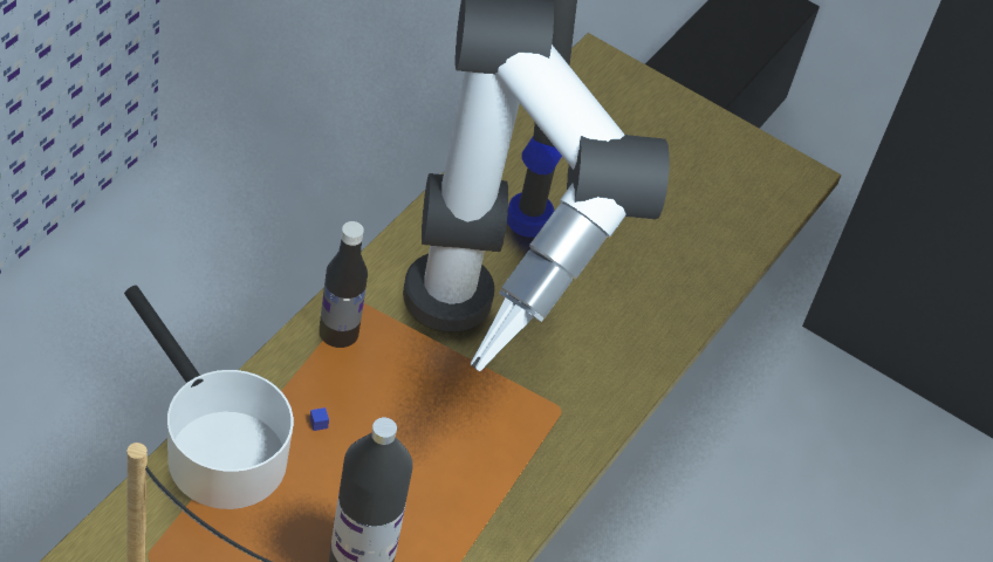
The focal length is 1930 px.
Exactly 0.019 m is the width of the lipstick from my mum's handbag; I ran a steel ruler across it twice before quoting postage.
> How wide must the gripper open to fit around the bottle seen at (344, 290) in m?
0.06 m.
